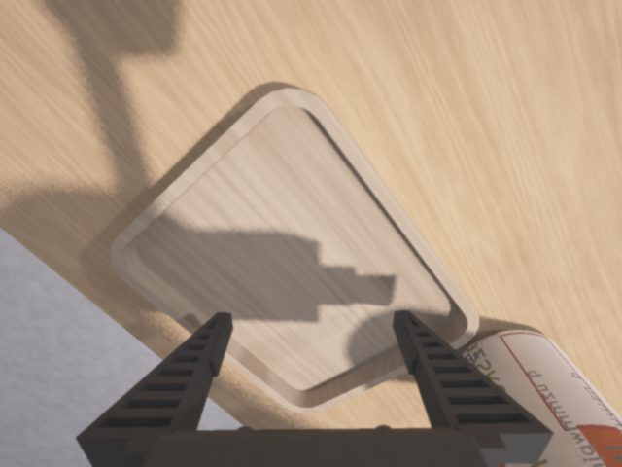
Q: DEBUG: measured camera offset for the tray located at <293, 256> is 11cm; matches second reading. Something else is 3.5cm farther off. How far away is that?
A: 14.5cm
